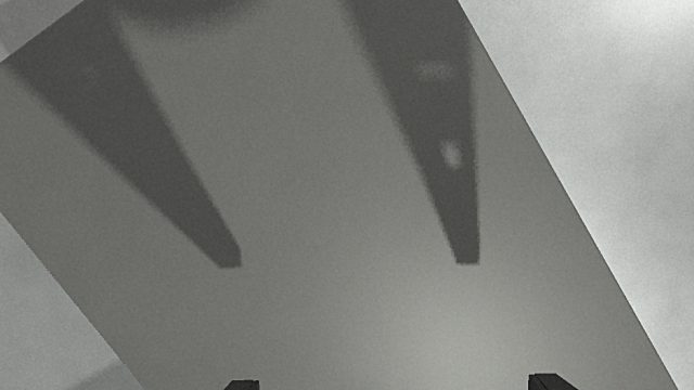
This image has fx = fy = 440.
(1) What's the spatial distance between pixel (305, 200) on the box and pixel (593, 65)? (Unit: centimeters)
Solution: 12.8 cm.
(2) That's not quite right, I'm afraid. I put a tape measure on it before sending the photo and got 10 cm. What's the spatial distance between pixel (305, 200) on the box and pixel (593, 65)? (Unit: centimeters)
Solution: 10 cm.
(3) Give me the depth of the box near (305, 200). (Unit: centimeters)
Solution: 9.6 cm.
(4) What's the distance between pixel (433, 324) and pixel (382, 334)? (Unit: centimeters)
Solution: 1.2 cm.
